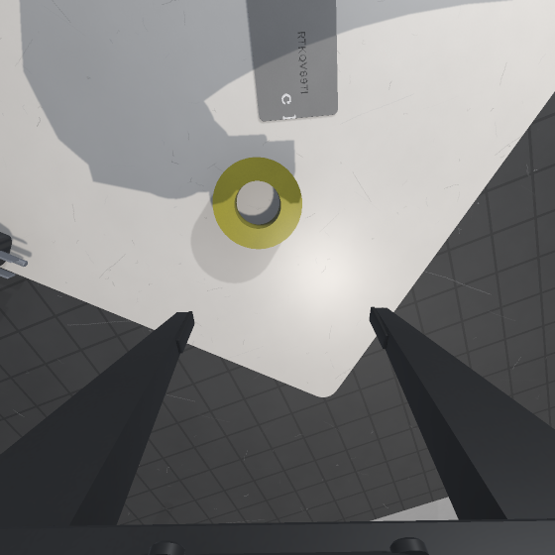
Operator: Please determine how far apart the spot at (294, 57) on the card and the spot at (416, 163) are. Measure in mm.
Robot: About 111 mm.
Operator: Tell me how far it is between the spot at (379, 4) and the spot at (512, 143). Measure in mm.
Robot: About 134 mm.
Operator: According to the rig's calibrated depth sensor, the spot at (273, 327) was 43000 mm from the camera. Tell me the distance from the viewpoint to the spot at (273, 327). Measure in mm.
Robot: That 43000 mm doesn't fit this picture. I'd estimate 251 mm.
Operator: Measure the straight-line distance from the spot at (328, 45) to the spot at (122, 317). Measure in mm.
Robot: About 251 mm.
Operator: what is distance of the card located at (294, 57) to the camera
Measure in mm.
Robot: About 184 mm.
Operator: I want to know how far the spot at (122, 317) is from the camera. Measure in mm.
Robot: About 240 mm.
